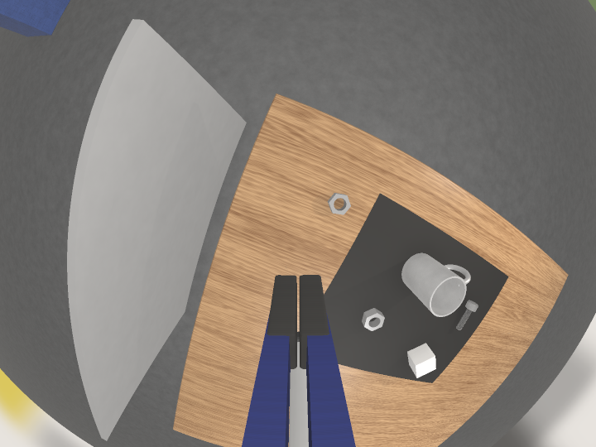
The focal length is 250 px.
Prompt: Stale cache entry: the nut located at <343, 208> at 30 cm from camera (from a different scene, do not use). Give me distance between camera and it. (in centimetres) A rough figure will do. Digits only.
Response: 40

